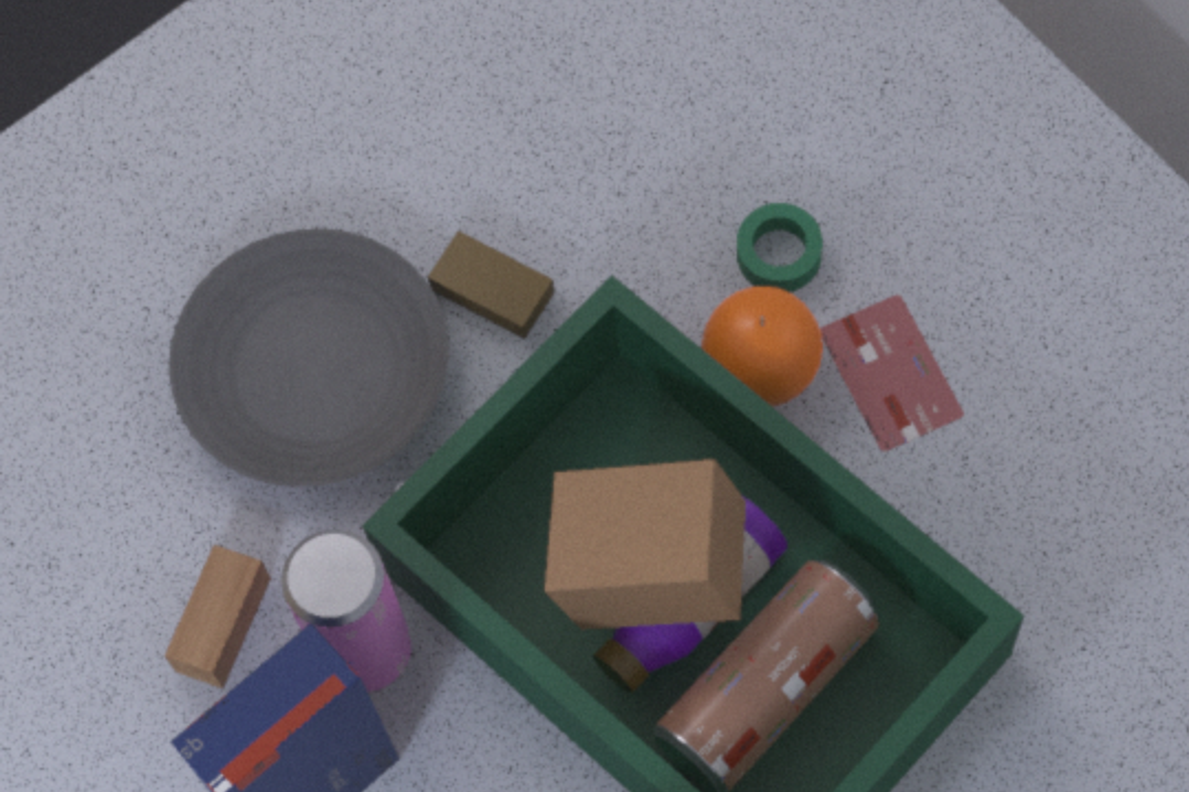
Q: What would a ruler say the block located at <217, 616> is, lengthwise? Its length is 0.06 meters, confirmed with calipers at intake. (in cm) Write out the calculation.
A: Real size ≈ 6.0 cm (as stated)
There's nothing to calculate: the length is 6.0 cm.
